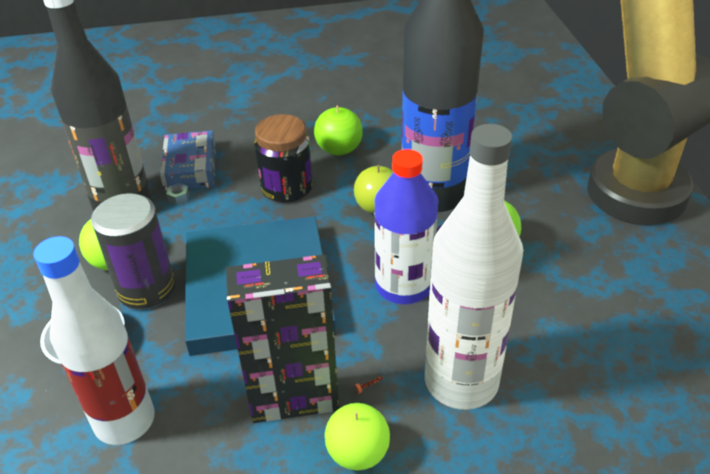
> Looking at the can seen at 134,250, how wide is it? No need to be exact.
around 6 cm
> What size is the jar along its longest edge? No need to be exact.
around 11 cm
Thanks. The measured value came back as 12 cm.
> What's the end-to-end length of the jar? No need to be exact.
12 cm
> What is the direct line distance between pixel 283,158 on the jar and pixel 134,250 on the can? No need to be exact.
around 25 cm
